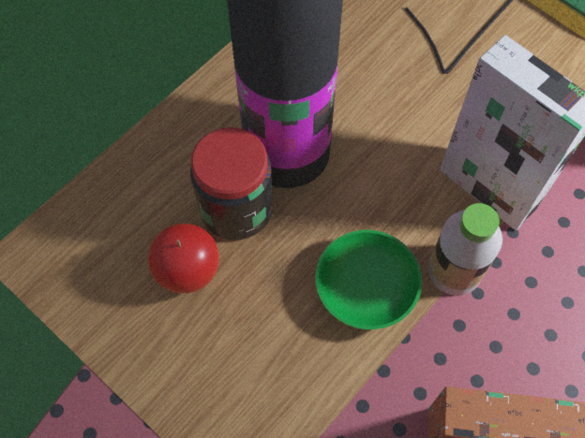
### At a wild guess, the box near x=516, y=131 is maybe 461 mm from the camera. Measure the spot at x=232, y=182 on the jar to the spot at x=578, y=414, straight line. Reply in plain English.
Just about 334 mm.

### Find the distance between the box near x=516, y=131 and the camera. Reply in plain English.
Roughly 642 mm from the viewpoint.

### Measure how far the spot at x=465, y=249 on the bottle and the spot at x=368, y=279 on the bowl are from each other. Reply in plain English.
About 112 mm, straight-line.

